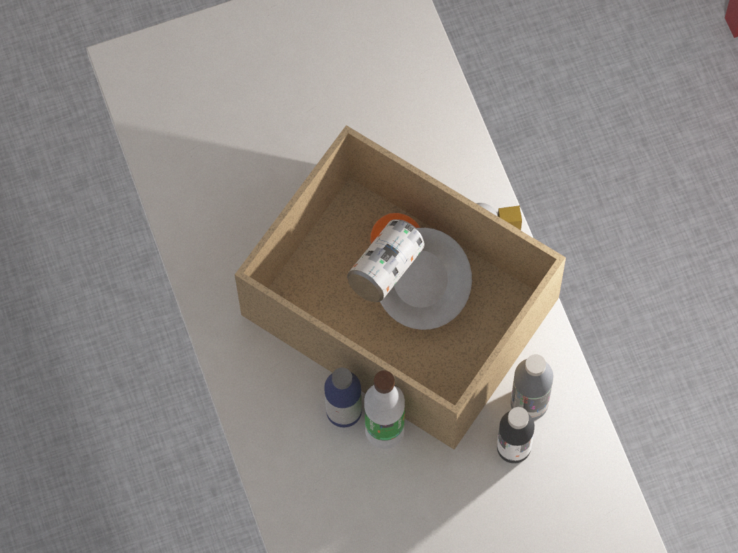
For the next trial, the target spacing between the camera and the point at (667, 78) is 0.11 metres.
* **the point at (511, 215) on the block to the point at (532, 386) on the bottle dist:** 0.34 metres
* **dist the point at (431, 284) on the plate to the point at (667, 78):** 1.22 metres
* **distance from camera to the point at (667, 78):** 4.73 metres
